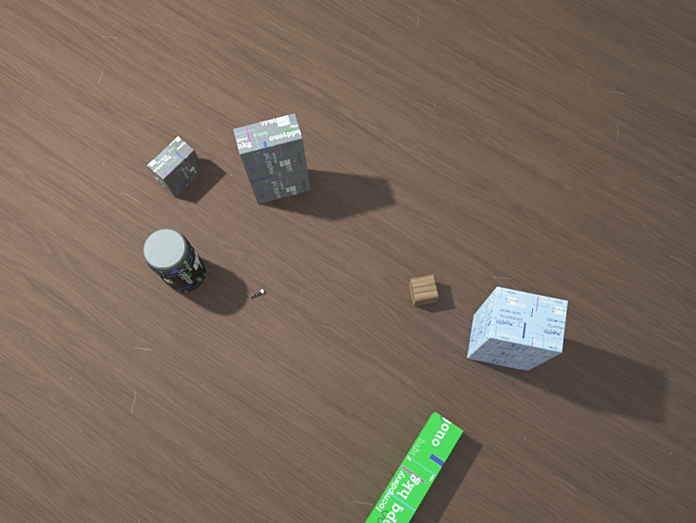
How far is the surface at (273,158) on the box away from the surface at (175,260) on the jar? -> 0.193 m
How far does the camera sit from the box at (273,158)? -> 0.9 m
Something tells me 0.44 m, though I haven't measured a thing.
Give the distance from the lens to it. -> 0.9 m
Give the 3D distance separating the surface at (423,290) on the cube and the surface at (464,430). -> 0.208 m
